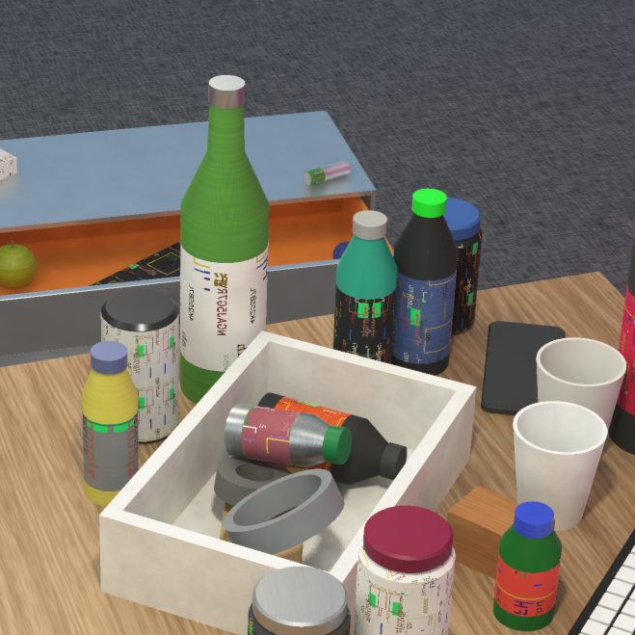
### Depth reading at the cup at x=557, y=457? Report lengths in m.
1.72

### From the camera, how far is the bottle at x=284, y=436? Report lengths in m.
1.72

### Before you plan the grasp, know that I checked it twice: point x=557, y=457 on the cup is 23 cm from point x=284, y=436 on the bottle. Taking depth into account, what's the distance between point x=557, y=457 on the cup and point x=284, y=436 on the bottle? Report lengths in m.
0.23

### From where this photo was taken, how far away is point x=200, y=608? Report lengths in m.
1.72

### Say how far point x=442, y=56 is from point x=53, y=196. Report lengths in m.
1.92

